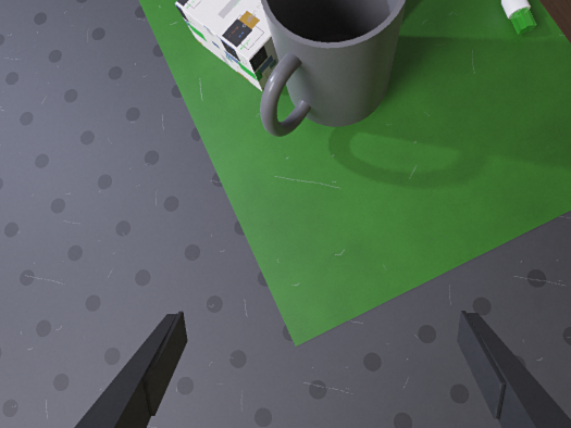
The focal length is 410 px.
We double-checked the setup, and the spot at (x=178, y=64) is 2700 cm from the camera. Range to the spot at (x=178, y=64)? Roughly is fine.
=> That 2700 cm doesn't fit this picture. I'd estimate 34 cm.
